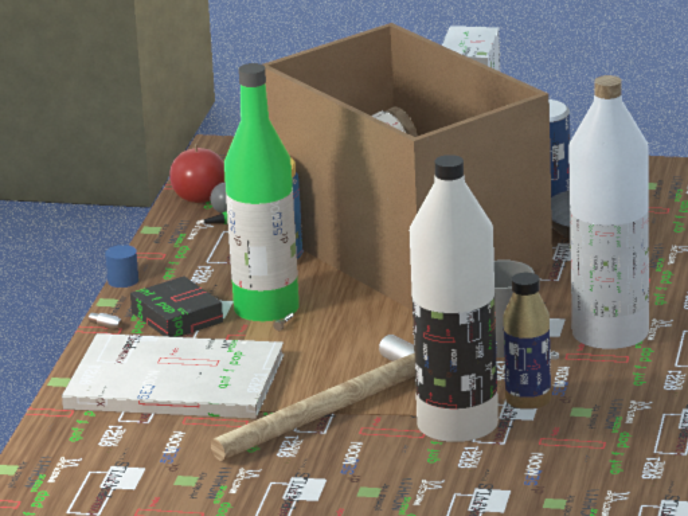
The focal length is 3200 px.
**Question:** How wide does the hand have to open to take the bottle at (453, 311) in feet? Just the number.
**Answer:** 0.3

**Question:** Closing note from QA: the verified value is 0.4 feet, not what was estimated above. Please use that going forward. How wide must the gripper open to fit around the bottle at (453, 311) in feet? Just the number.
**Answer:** 0.4

